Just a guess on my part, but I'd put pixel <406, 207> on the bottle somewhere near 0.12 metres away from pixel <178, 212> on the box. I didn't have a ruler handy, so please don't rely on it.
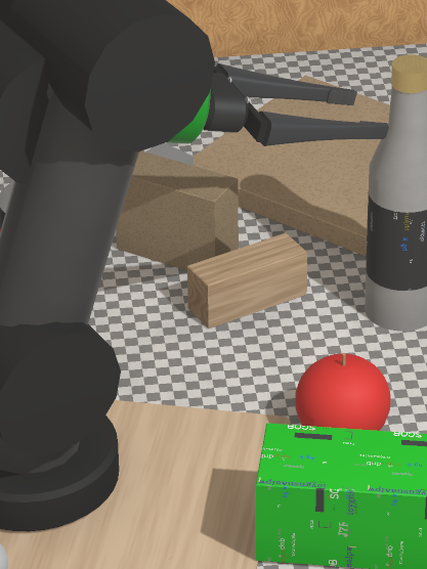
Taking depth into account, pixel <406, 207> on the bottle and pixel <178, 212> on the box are 0.21 metres apart.
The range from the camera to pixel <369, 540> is 1.72 metres.
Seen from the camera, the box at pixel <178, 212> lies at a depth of 2.02 metres.
